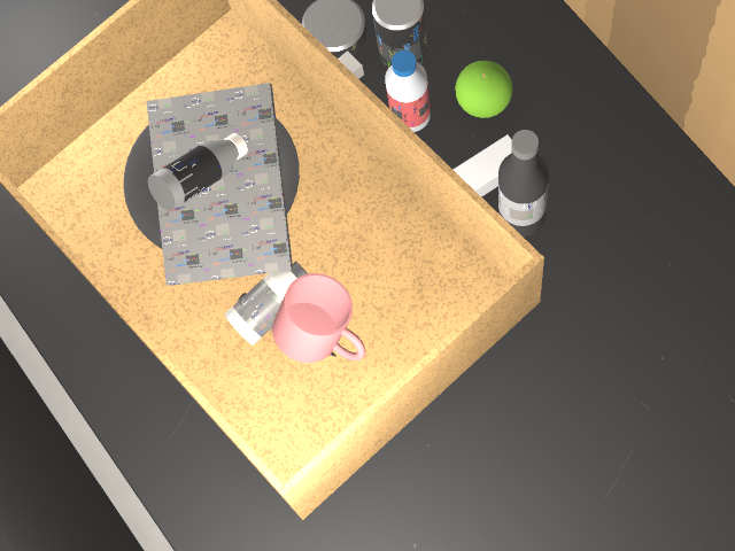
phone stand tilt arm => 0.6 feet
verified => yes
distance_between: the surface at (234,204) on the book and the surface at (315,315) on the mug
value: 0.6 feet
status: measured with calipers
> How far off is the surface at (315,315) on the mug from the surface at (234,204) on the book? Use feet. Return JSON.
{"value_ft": 0.6}
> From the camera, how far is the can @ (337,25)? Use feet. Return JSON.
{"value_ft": 6.7}
